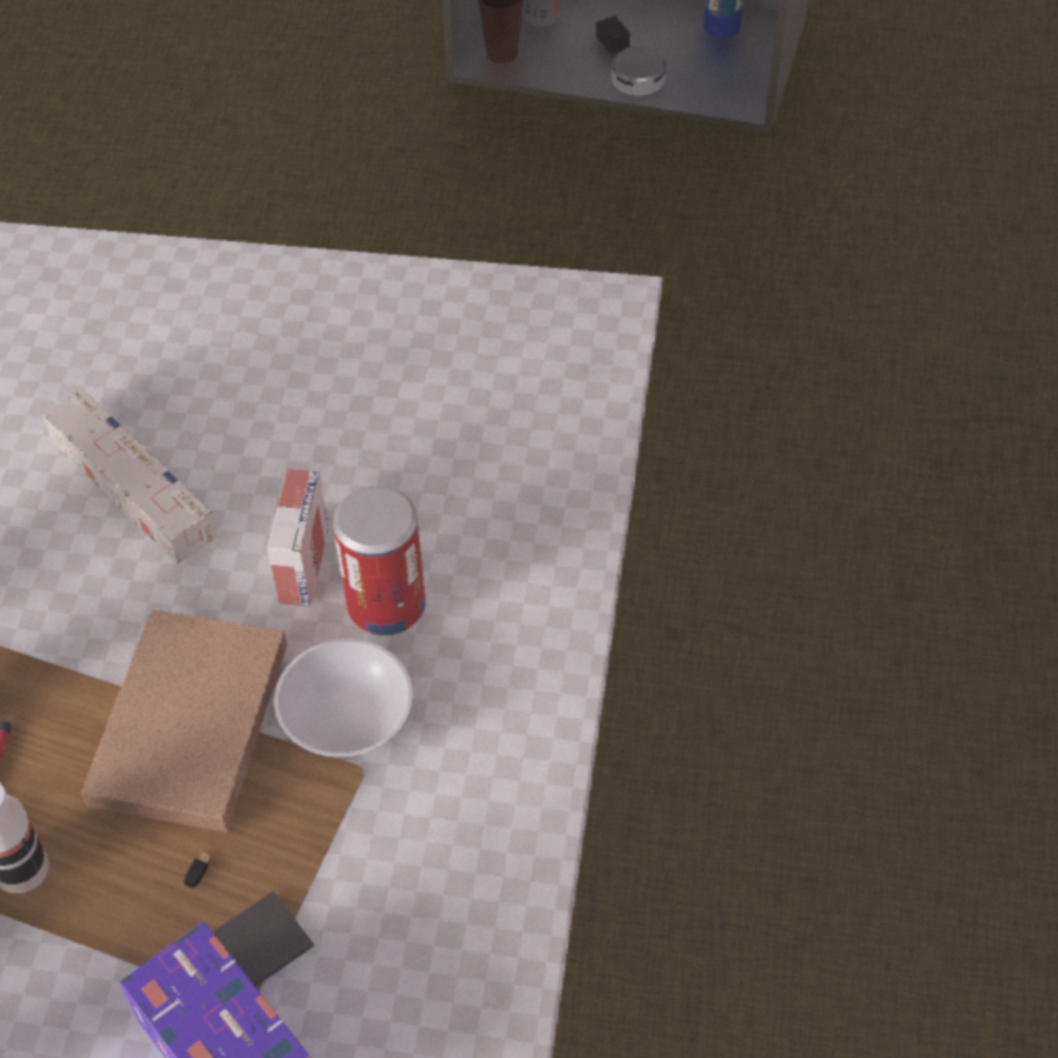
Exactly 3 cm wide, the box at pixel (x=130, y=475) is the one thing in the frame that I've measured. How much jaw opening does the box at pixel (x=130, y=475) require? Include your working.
True size = 3.0 cm (your figure)
There's nothing to calculate: the width is 3.0 cm.
